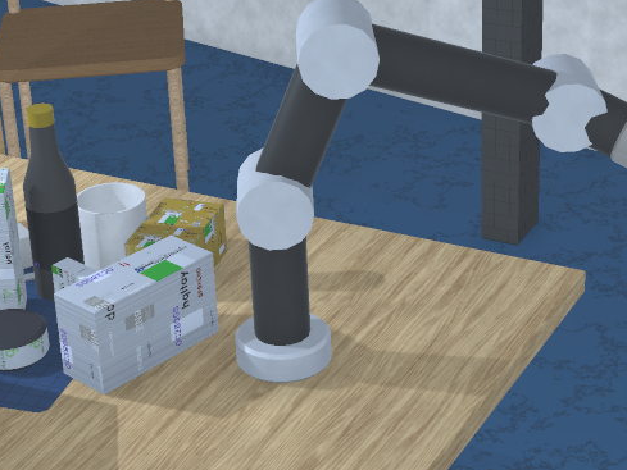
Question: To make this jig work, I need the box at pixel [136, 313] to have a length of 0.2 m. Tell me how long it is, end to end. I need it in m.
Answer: 0.18 m

